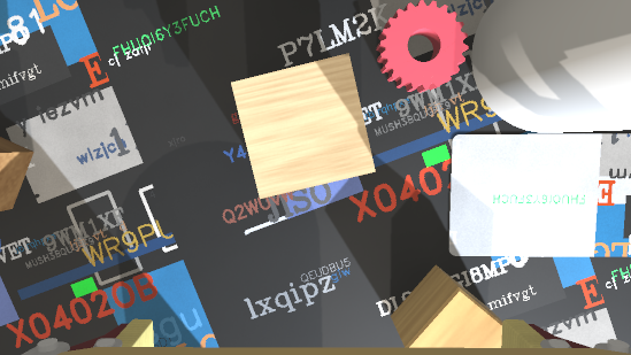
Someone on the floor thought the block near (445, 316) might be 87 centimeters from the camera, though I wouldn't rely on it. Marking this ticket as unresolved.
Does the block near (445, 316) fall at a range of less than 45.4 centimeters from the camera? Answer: Yep.
